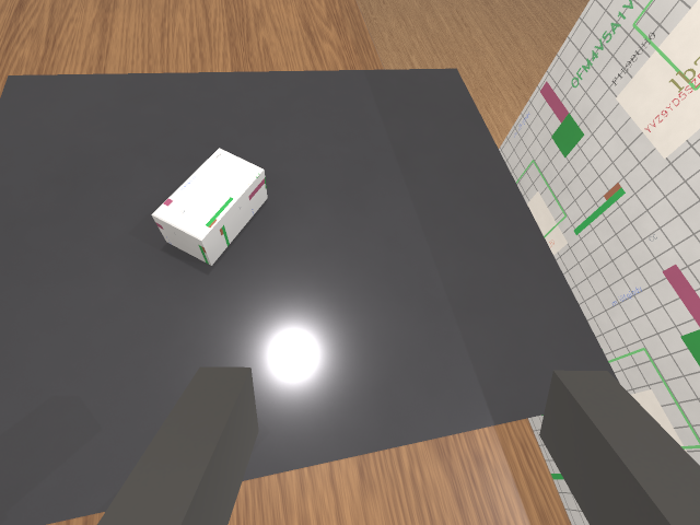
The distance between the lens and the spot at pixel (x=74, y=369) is 20.8 cm.
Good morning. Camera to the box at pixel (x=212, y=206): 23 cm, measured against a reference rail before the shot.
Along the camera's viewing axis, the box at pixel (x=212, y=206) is 23 cm out.
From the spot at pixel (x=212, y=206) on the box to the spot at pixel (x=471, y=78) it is 153.4 cm.
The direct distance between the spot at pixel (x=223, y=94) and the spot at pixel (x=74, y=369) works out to 23.8 cm.
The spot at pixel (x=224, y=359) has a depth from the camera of 21.7 cm.
